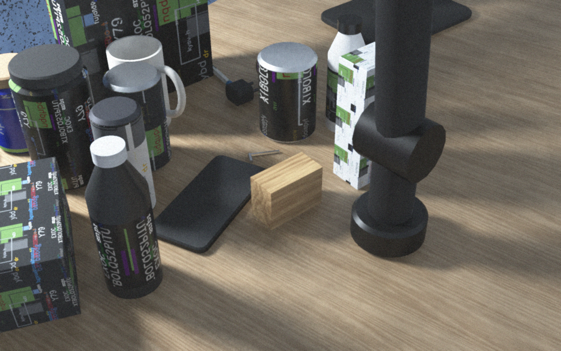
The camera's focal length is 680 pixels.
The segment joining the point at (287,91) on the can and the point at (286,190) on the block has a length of 14.9 cm.
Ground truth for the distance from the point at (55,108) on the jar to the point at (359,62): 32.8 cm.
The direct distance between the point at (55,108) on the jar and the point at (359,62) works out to 32.8 cm.
